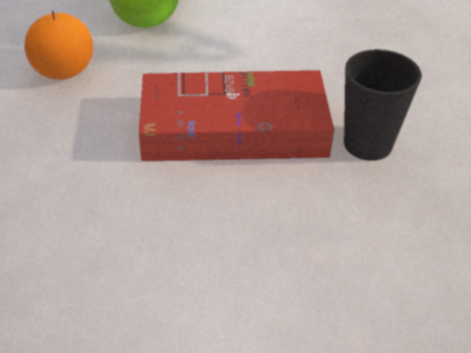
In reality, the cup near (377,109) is 5.7 cm wide.
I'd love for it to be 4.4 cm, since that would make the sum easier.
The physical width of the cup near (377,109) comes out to 5.7 cm.
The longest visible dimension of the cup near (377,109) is 10.1 cm.
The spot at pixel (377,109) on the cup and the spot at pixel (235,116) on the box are 12.9 cm apart.
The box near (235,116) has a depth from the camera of 66.2 cm.
